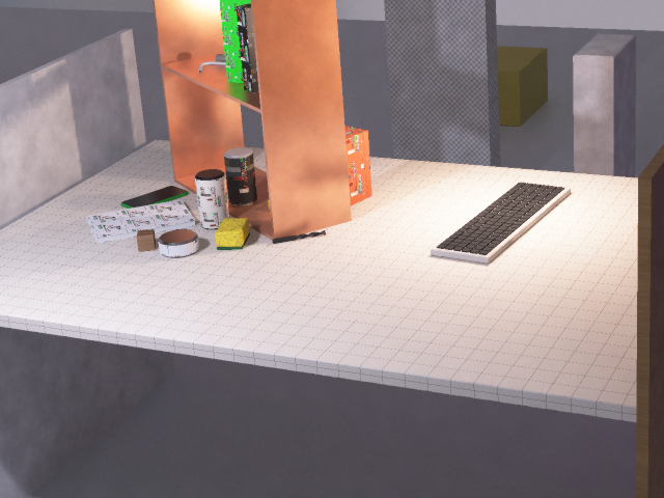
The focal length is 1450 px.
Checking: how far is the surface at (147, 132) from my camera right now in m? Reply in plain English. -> Looks like 6.33m.
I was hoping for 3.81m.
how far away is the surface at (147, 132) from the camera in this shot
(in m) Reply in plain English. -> 6.33m from the camera.
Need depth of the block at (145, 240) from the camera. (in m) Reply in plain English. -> Somewhere near 3.1m.
